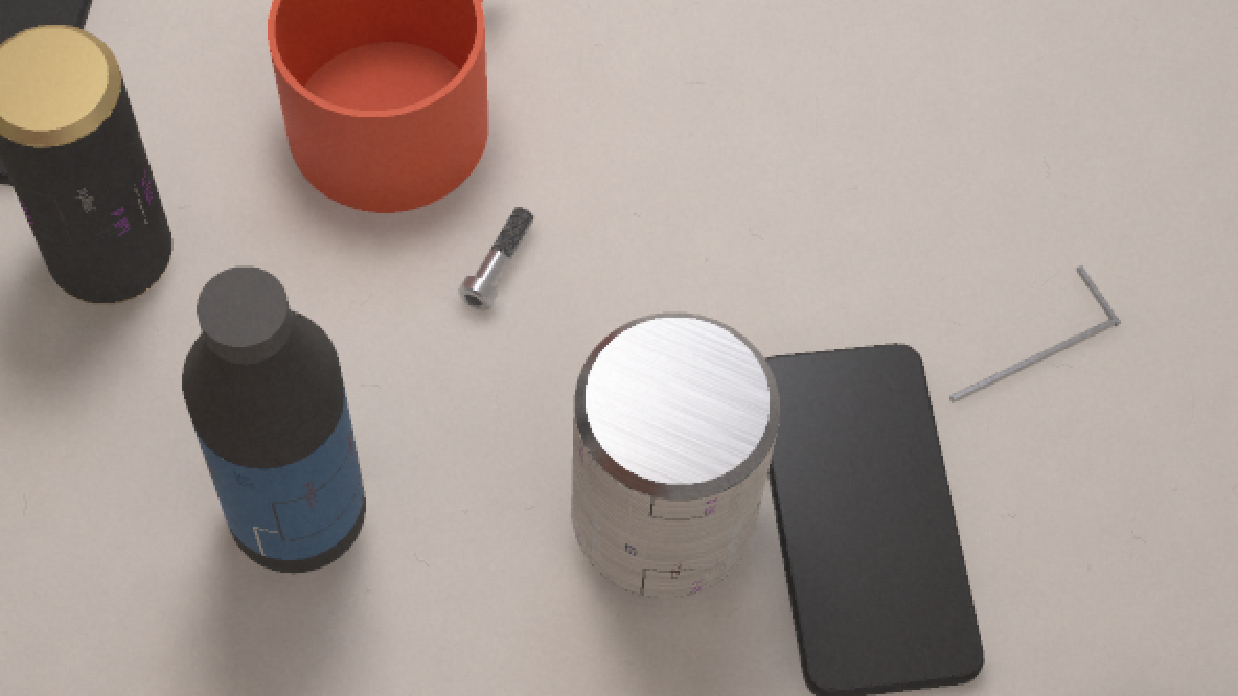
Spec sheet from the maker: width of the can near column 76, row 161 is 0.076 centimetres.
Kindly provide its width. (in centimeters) Roughly 5.1 centimetres. The 0.076 centimetres figure must have the wrong number or unit.
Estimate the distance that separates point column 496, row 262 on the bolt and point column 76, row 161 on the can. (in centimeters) That's roughly 18.6 centimetres.
